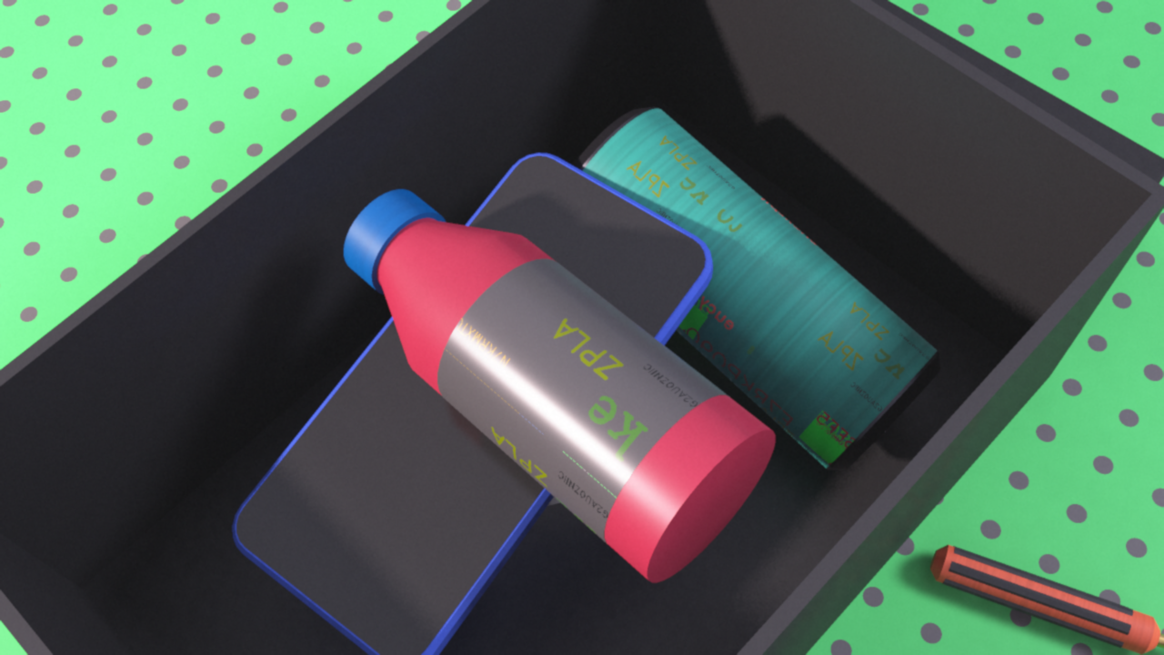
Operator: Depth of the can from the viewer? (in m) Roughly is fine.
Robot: 0.39m
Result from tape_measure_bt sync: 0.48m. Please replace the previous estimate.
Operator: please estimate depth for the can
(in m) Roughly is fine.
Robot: 0.48m
